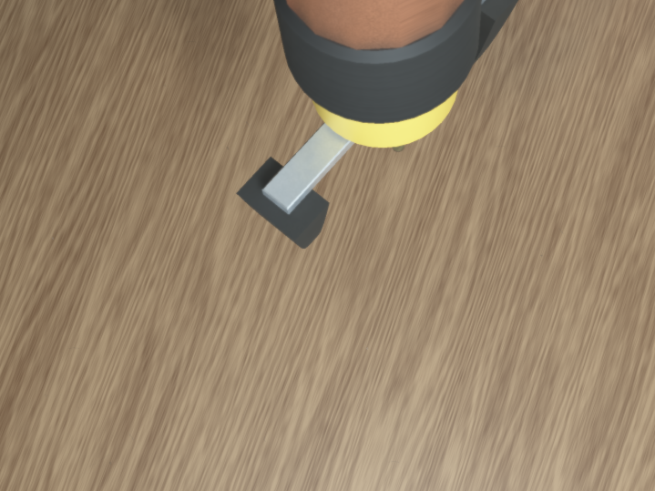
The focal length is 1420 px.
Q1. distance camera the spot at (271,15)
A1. 76.6 centimetres.

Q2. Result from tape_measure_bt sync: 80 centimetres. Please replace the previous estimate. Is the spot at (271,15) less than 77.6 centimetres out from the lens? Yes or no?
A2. No.

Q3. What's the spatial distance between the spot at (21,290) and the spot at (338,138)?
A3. 28.3 centimetres.

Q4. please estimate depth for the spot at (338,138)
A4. 56.1 centimetres.

